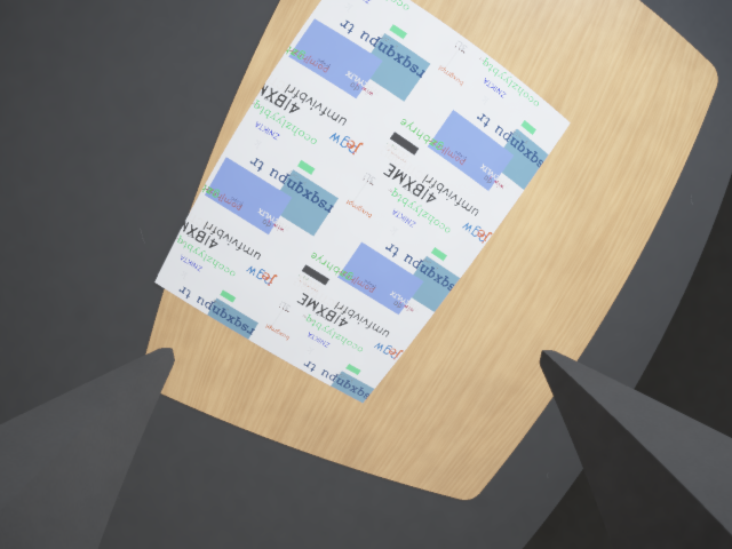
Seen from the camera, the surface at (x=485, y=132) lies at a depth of 334 millimetres.
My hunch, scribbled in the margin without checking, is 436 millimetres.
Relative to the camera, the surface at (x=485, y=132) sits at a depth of 334 millimetres.
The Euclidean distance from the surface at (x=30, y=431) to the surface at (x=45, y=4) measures 396 millimetres.
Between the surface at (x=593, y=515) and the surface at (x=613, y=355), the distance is 379 millimetres.
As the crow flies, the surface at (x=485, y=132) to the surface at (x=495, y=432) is 280 millimetres.
